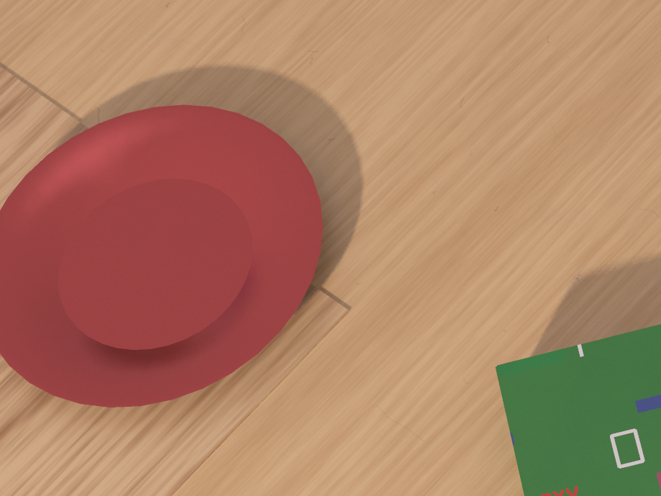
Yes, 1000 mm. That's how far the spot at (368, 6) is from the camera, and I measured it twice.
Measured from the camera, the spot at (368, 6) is 1000 mm away.
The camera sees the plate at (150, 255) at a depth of 949 mm.
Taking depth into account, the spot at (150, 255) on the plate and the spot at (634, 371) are 216 mm apart.
